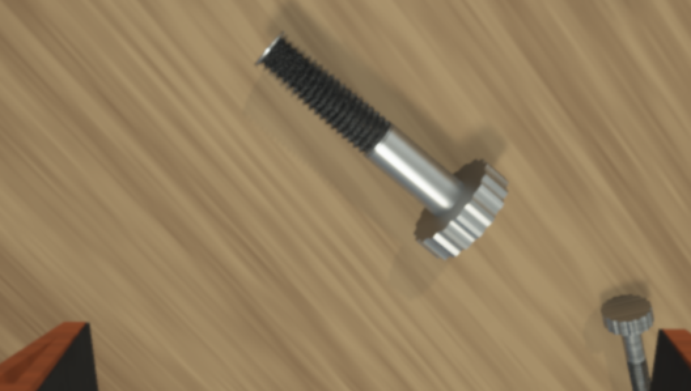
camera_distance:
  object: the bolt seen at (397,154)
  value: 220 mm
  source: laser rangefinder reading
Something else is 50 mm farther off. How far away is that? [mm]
270 mm.
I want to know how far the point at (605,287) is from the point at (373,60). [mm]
116 mm.
